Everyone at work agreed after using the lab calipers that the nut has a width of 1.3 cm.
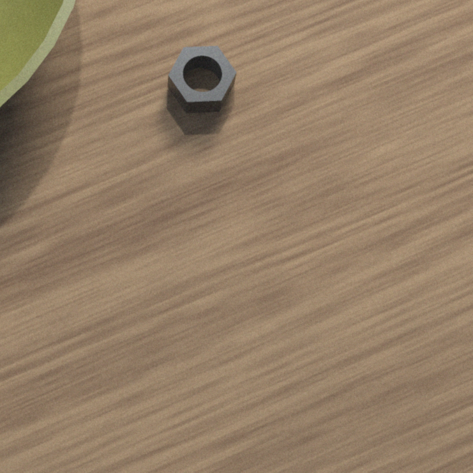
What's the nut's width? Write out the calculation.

True size = 1.3 cm (your figure)
Answer: 1.3 cm
